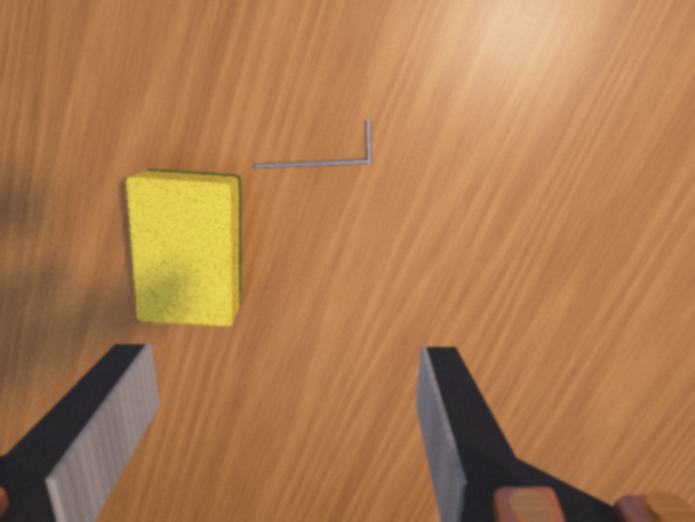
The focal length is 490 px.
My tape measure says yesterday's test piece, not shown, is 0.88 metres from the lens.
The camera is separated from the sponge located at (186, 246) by 0.297 metres.
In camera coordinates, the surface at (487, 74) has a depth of 0.298 metres.
